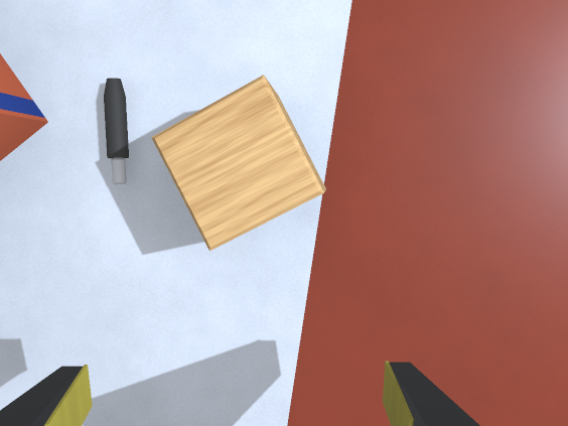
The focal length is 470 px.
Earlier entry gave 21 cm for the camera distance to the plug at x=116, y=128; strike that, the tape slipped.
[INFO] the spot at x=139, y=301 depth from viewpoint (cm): 20.3
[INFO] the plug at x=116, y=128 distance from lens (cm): 19
